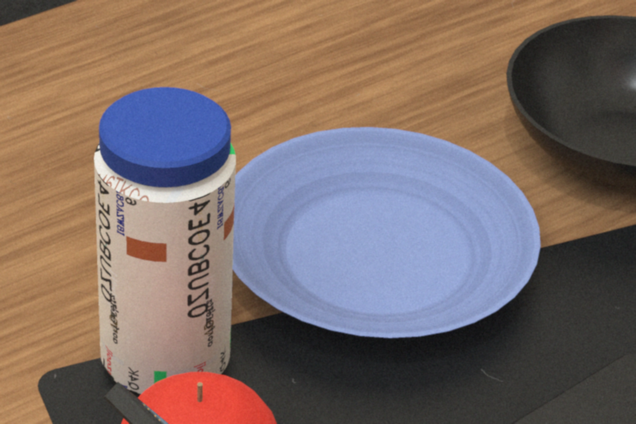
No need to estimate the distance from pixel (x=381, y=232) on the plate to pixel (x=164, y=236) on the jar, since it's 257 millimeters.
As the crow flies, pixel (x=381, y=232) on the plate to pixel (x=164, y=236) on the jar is 257 millimeters.
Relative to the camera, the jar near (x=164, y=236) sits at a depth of 1067 millimeters.
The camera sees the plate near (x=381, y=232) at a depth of 1287 millimeters.
